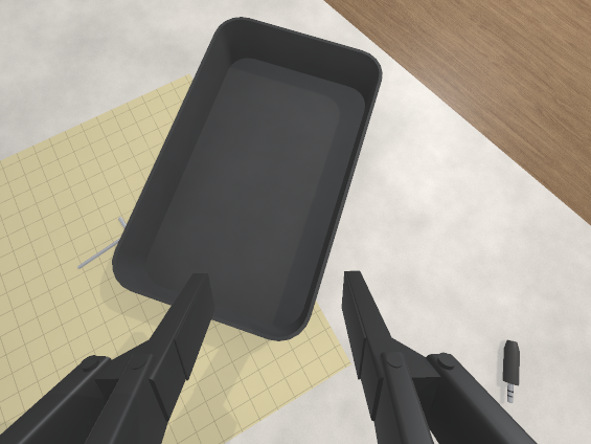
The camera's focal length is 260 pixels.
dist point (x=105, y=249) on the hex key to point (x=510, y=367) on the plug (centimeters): 33.7
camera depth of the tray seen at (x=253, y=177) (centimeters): 23.1
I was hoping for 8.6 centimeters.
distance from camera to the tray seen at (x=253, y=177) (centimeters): 23.1
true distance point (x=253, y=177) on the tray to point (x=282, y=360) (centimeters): 15.4
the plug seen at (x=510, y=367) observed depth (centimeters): 20.2
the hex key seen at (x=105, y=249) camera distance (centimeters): 21.4
